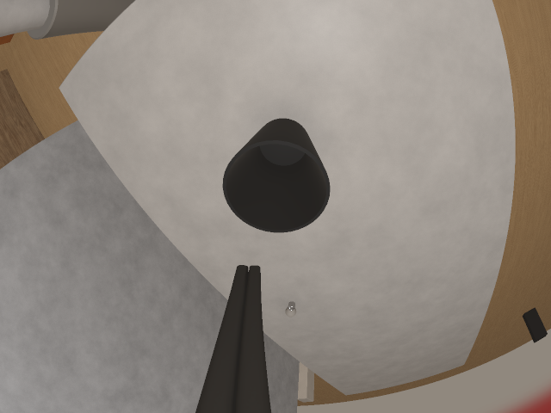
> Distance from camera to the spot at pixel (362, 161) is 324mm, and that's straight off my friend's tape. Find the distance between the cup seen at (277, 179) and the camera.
311mm
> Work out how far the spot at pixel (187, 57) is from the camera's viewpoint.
261mm
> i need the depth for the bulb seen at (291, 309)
505mm
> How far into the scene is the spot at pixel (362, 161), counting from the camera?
324mm
